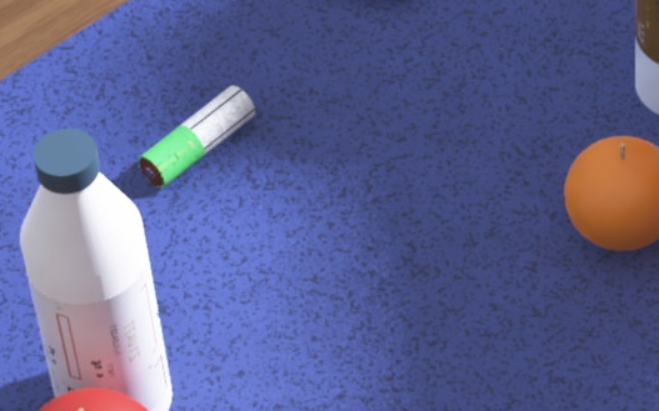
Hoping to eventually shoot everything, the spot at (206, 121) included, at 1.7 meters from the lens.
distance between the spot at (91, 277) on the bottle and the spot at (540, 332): 0.26 meters.
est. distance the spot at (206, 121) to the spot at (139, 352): 0.2 meters.
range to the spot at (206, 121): 1.69 meters.
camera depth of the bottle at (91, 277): 1.48 meters.
